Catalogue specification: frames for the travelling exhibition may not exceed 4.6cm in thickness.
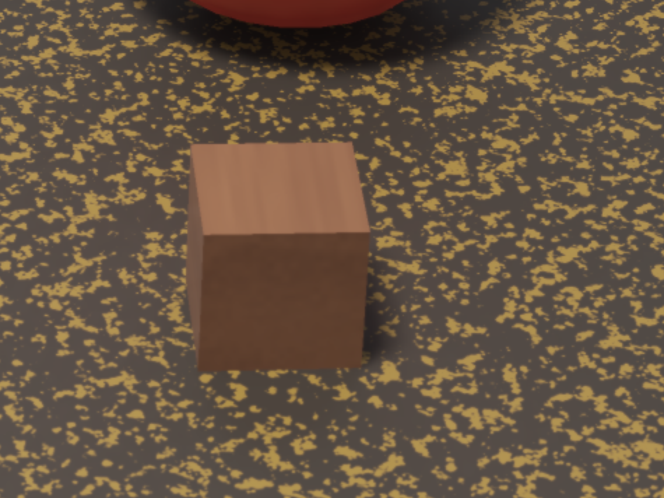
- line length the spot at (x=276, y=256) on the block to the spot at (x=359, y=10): 10.5cm
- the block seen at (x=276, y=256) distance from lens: 72.5cm
